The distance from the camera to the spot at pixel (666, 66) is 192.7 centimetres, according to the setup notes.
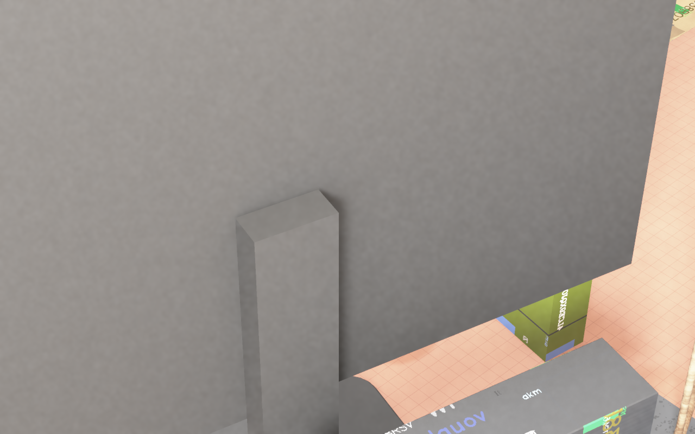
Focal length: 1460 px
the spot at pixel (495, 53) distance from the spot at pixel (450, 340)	45.7 centimetres
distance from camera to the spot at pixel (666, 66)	192.7 centimetres
